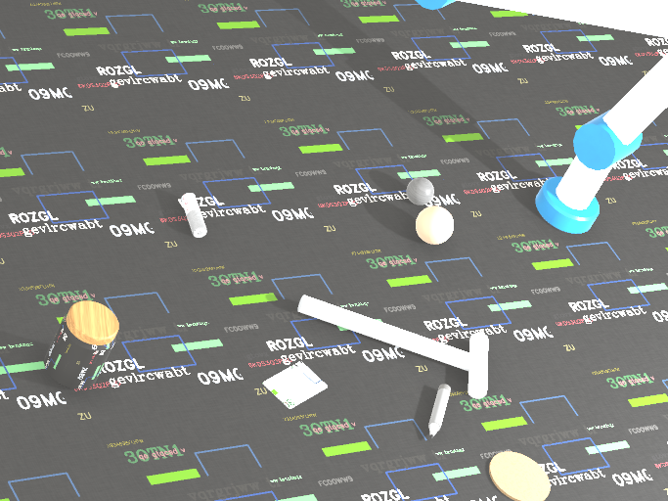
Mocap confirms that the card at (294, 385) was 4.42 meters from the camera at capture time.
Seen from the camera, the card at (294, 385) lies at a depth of 4.42 meters.
